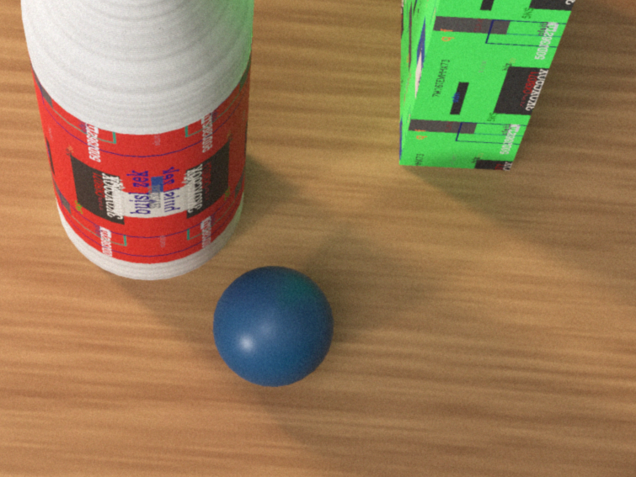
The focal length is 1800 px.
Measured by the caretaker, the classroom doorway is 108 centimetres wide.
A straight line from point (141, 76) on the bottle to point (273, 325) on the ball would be 11 centimetres long.
